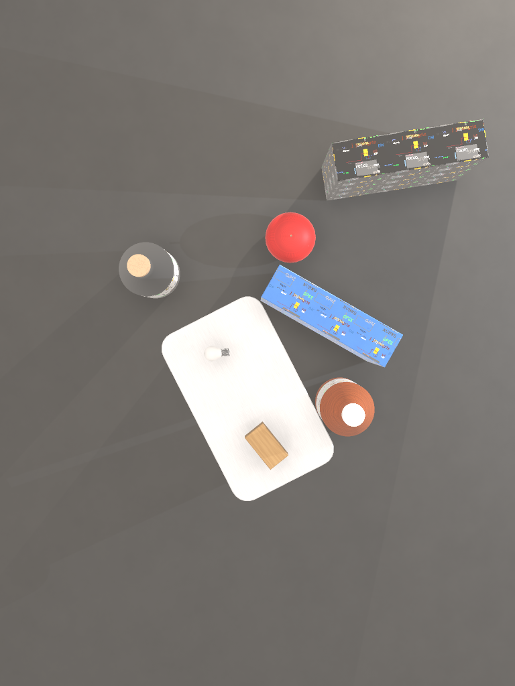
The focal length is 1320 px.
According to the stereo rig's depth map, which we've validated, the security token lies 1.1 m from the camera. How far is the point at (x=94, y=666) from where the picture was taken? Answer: 2.1 m.
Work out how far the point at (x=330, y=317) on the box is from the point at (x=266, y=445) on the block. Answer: 0.2 m.
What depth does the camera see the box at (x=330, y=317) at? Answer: 1.8 m.
